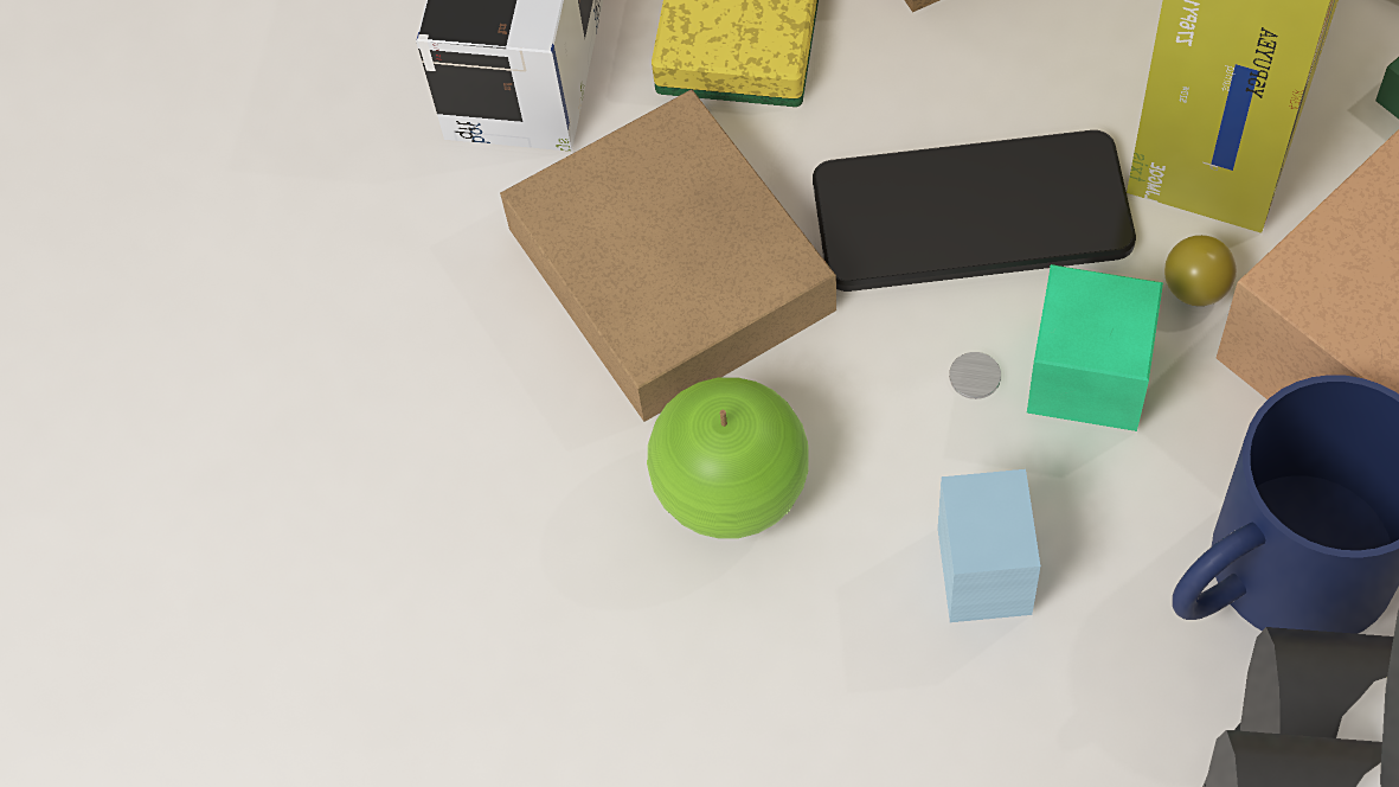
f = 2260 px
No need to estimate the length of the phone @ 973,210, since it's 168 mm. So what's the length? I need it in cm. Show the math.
Physical size ≈ 16.8 cm (your figure)
So the length is 16.8 cm.
